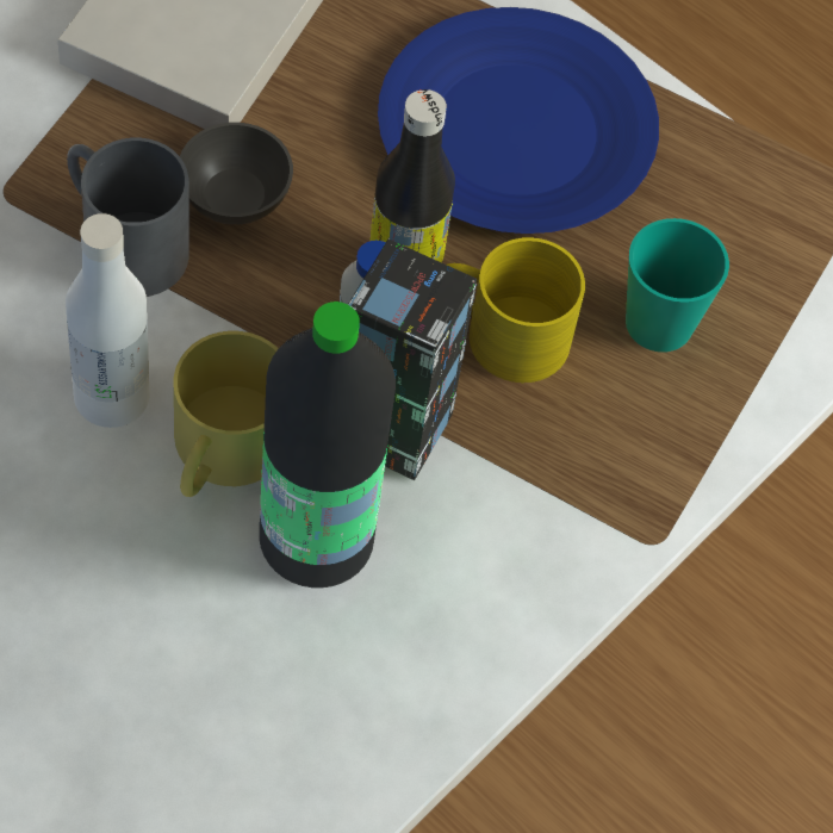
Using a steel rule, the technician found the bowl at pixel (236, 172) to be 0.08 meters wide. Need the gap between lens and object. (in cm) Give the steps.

Real size = 8.0 cm (your figure)
Opposite edges: (188, 182), (293, 162)
Size in the image = sqrt((293 - 188)**2 + (182 - 162)**2) = 107 px
Focal length ~ 2390 px
Distance = focal length * real size / size in the image = 2390 * 8.0 / 107 = 178.7 cm
